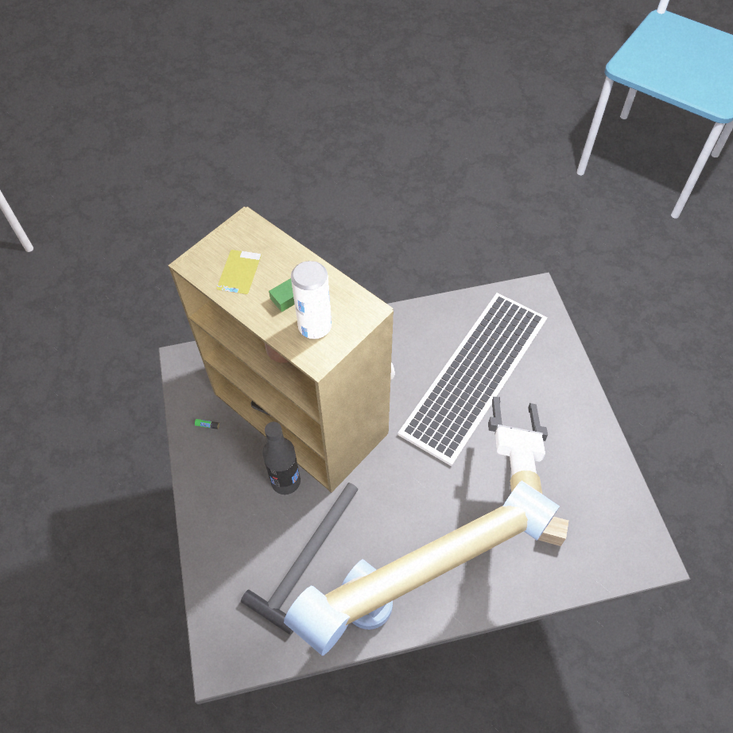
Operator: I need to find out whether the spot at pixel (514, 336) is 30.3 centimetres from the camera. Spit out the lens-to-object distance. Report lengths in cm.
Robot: 169.4 centimetres
